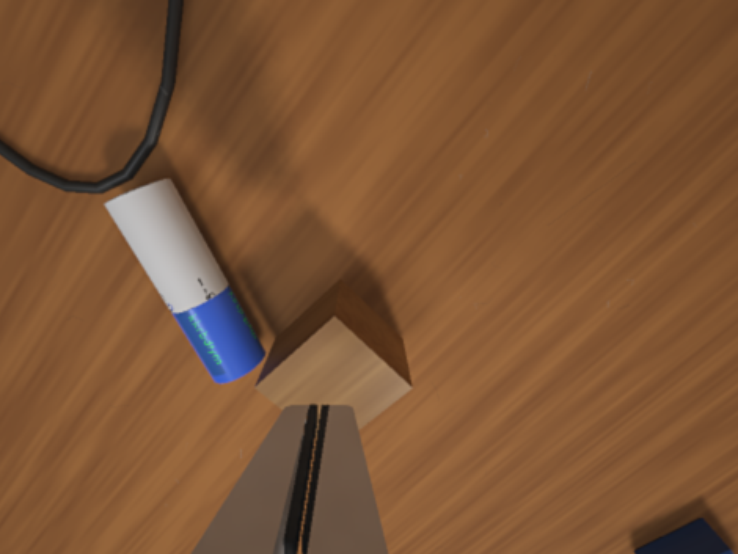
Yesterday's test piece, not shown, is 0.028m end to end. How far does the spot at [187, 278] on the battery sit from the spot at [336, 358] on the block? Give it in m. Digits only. 0.055
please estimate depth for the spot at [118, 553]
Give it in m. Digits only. 0.198
